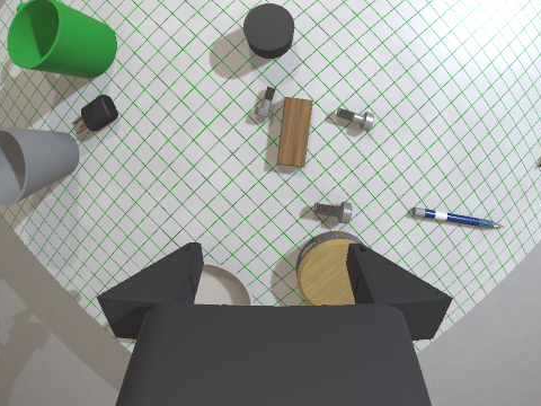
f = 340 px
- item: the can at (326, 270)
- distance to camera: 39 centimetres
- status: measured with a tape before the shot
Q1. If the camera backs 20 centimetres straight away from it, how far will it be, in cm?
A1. That would be 59 centimetres.

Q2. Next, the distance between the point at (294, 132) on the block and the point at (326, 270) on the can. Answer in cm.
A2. Straight line: 16.2 centimetres.

